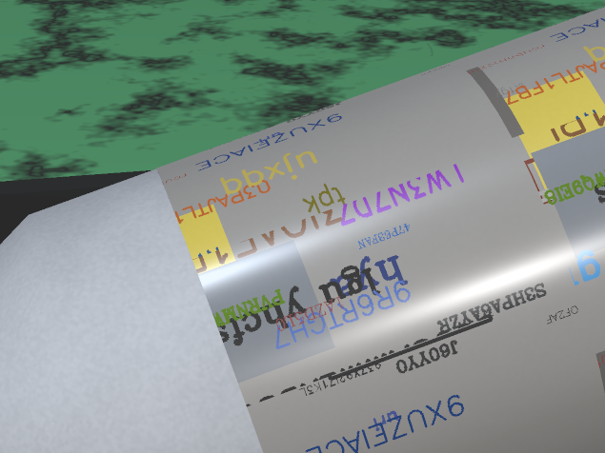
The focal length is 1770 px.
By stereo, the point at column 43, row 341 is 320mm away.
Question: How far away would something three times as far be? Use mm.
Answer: That would be 960mm.

